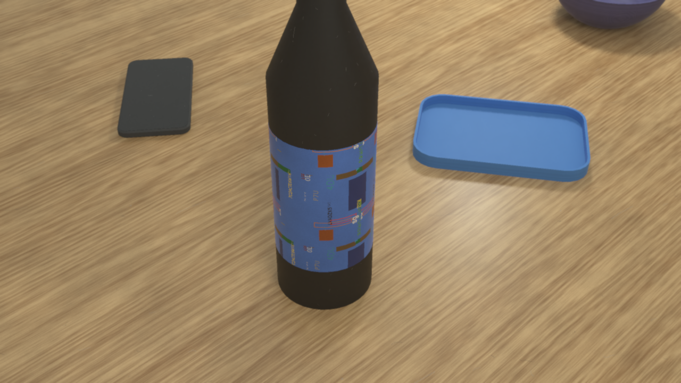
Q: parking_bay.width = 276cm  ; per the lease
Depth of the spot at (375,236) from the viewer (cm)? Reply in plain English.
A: It's 70cm away.
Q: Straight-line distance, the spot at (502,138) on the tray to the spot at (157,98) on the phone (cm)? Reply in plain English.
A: Around 36cm, point to point.
